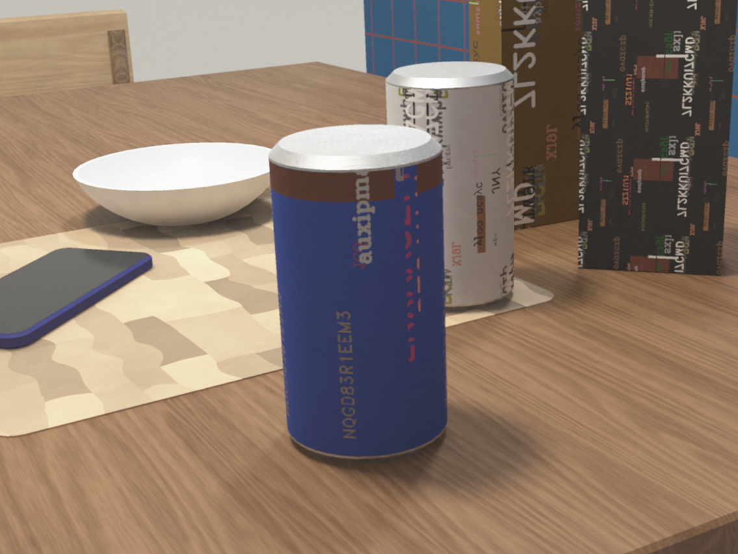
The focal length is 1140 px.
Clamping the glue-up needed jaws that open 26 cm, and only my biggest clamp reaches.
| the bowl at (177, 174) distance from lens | 86 cm |
